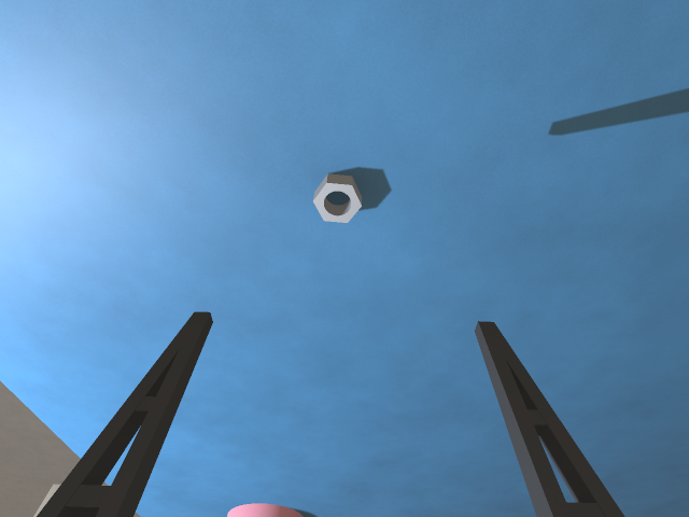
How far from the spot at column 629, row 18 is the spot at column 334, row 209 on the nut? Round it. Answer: 13cm.
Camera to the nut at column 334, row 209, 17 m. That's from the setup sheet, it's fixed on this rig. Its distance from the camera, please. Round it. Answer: 17 m can't be right. It looks like about 17cm.
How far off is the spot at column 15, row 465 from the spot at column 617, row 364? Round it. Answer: 249cm.
